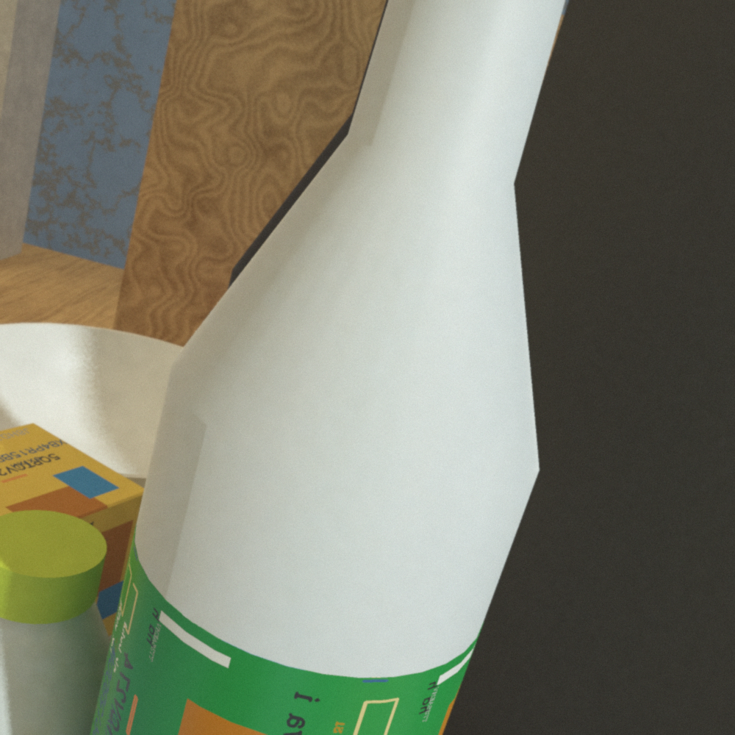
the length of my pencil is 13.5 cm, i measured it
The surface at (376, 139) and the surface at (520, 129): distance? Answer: Straight line: 2.5 cm.
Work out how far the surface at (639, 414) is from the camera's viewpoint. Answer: Close to 30.8 cm.
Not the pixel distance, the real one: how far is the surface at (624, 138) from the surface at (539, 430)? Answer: It comes to 11.3 cm.
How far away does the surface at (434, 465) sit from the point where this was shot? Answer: I'd estimate 15 cm.
